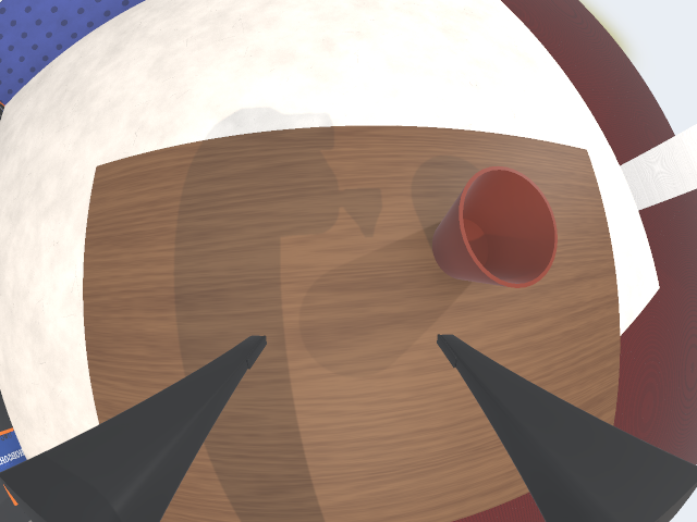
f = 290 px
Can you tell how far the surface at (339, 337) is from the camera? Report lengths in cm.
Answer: approx. 24.8 centimeters
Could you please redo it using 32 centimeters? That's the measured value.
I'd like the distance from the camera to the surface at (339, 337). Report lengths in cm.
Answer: 32 centimeters
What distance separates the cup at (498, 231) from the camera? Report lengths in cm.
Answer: approx. 32.2 centimeters
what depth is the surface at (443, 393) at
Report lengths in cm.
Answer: approx. 31.9 centimeters
